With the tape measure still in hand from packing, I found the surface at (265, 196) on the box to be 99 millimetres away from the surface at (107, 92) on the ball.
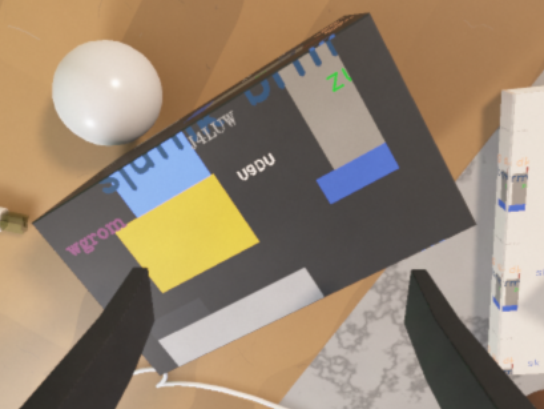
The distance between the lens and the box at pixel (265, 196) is 187 millimetres.
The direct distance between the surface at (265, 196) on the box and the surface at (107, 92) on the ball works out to 99 millimetres.
